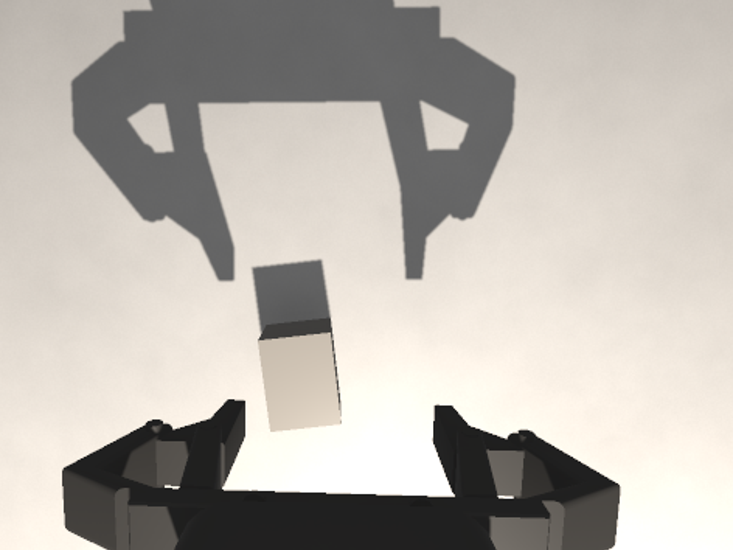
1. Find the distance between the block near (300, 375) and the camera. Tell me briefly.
Roughly 176 millimeters from the viewpoint.
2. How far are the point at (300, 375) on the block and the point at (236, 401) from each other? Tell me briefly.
Just about 29 millimeters.
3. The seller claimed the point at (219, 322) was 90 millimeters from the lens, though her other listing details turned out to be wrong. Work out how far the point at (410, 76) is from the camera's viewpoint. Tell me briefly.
Approximately 185 millimeters.
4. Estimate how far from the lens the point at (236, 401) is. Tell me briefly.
Depth: 152 millimeters.
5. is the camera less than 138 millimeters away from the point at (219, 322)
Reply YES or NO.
NO
